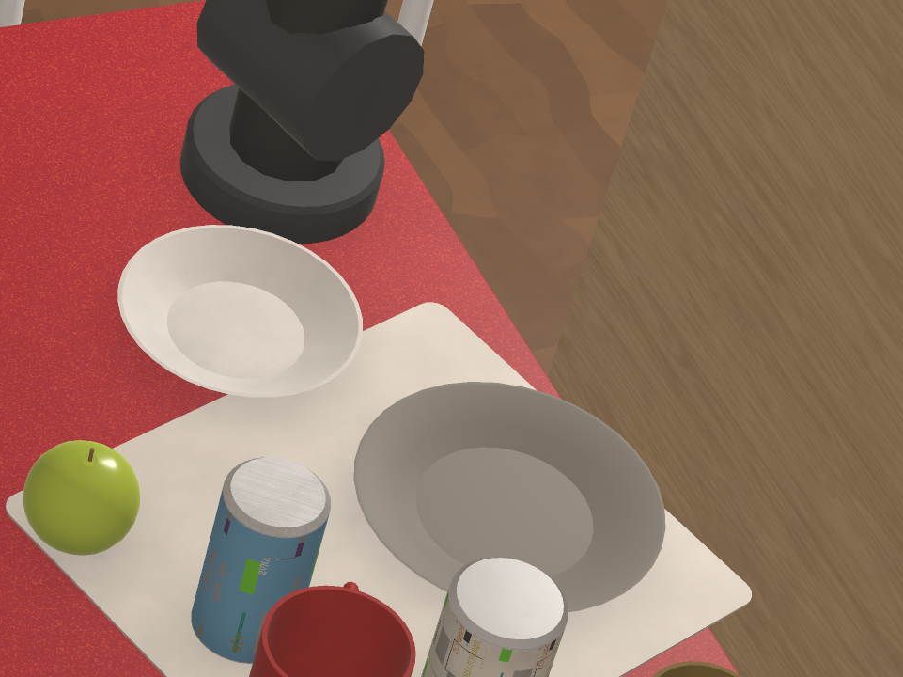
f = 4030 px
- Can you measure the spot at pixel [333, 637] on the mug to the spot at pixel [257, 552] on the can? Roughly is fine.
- about 7 cm
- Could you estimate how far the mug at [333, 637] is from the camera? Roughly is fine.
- about 242 cm
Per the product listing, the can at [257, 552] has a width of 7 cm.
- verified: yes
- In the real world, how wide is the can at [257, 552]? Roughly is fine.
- 7 cm
